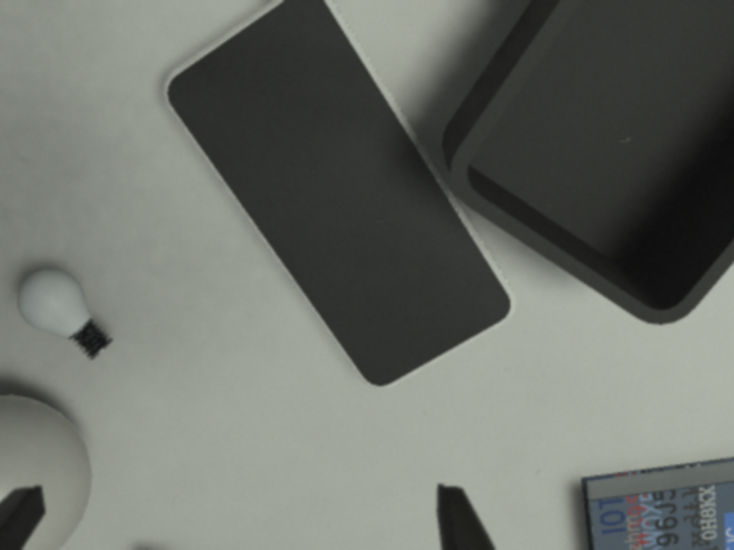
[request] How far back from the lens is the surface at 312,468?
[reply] 12.8 inches, roughly.
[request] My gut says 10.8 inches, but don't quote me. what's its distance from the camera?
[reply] The surface at 312,468 sits about 12.8 inches away.
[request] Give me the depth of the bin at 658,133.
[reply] About 10.7 inches.
